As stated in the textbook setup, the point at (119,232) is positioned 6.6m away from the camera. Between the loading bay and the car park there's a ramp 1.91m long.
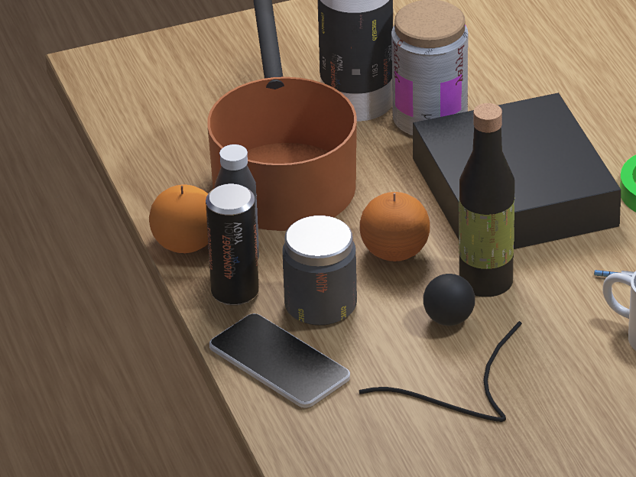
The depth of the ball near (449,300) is 4.45m.
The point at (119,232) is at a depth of 6.6m.
